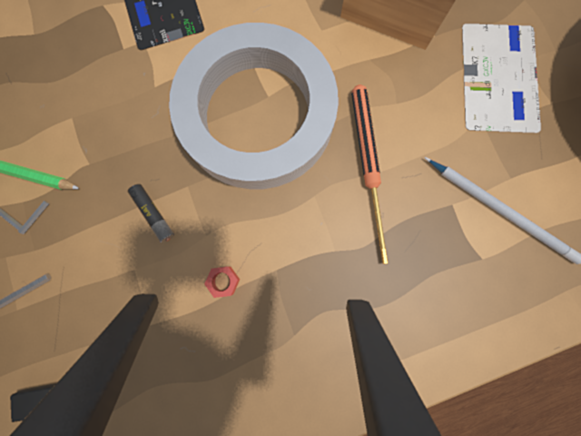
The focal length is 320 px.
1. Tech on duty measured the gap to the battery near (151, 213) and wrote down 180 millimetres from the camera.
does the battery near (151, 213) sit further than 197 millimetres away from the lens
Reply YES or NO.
NO
